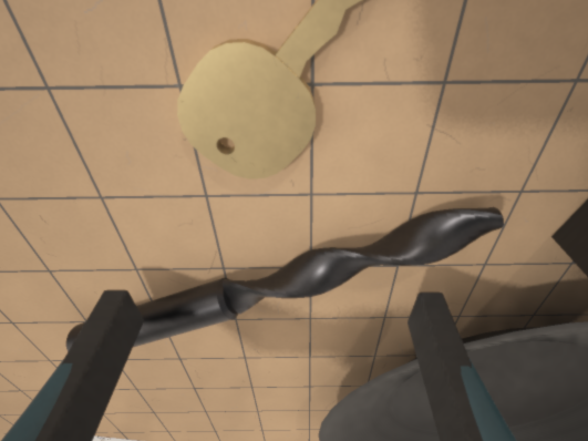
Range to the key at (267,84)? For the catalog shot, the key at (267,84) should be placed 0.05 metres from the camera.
0.06 metres.
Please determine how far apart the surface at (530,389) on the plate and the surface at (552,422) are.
0.04 metres.
